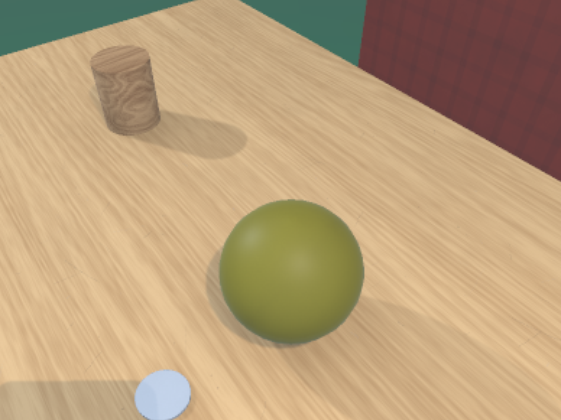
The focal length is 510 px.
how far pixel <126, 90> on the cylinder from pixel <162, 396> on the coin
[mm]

about 218 mm

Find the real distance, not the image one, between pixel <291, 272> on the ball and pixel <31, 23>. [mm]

about 2470 mm

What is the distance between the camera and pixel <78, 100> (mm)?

about 413 mm

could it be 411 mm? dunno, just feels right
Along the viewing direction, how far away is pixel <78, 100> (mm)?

about 413 mm

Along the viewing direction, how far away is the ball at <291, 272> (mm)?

about 203 mm

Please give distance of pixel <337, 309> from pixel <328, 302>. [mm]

about 7 mm

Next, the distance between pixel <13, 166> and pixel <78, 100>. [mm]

about 90 mm

